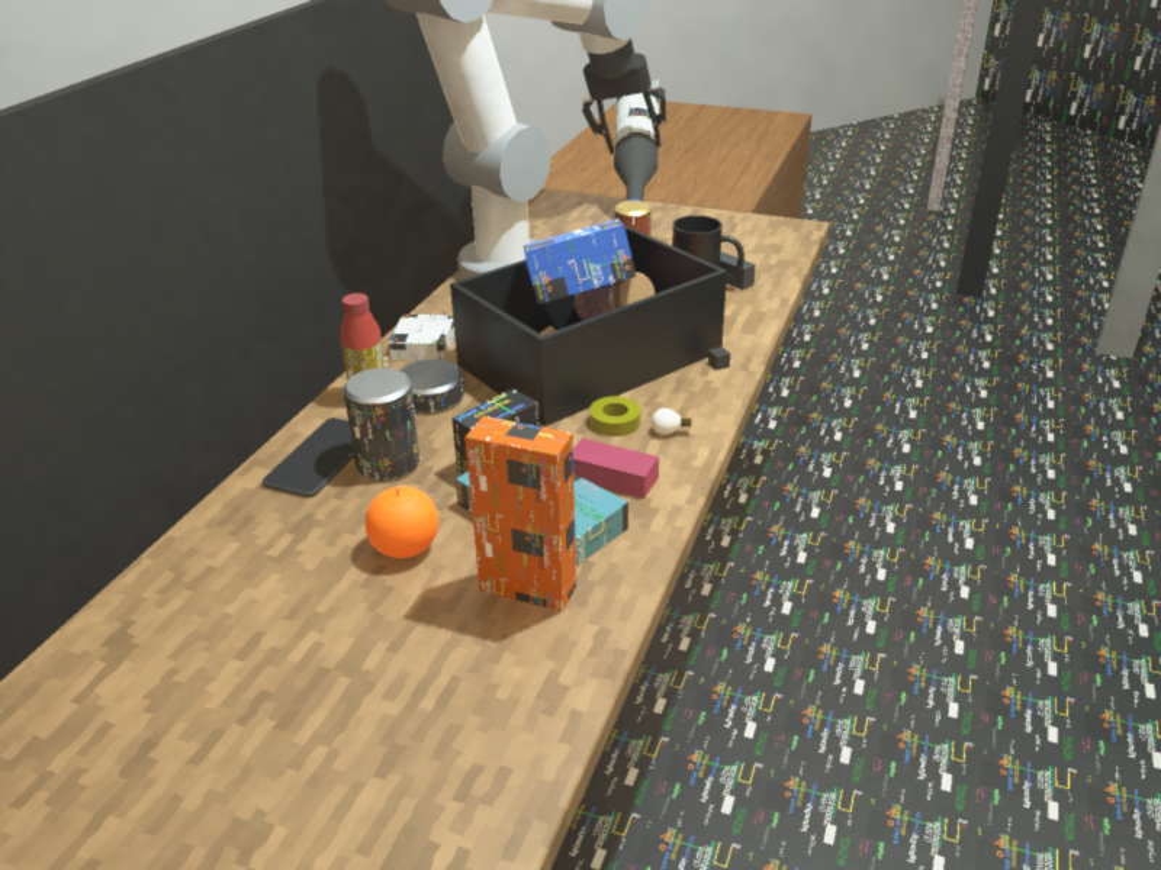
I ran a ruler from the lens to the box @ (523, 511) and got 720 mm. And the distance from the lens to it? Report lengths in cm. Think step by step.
Distance ≈ 72.0 cm (given)
So the depth is 72.0 cm.
